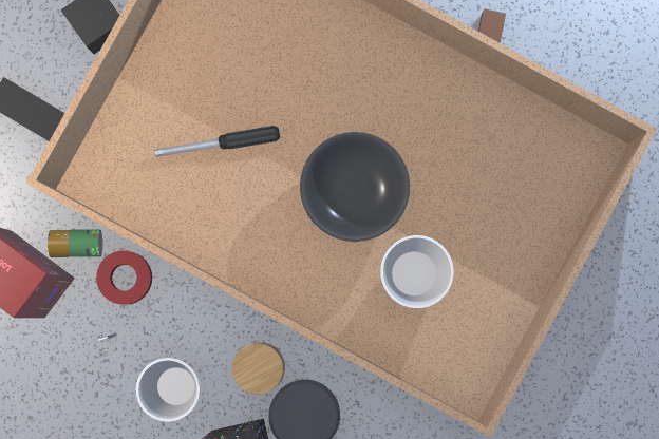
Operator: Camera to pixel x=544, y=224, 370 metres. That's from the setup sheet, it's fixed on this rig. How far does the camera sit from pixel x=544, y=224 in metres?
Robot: It looks closer to 1.82 metres, so I'd double-check that 370 metres.
